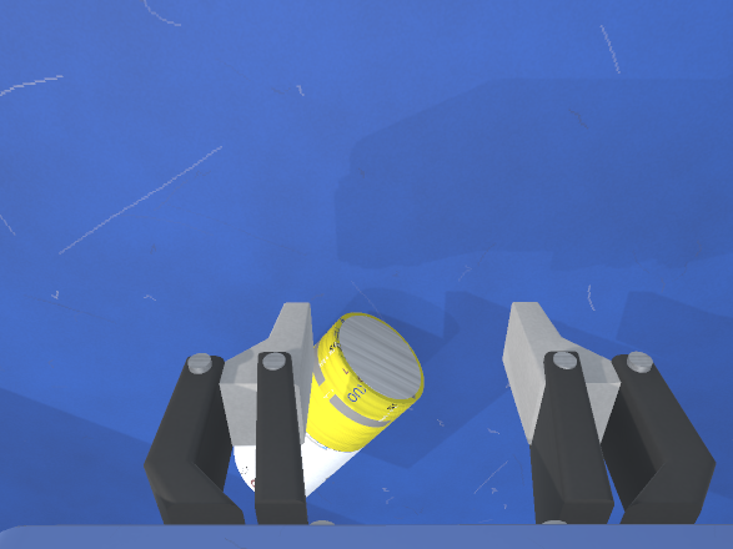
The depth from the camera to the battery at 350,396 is 154 mm.
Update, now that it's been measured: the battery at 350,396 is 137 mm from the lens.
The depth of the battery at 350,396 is 137 mm.
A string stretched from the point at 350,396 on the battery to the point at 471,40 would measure 85 mm.
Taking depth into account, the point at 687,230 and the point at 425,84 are 77 mm apart.
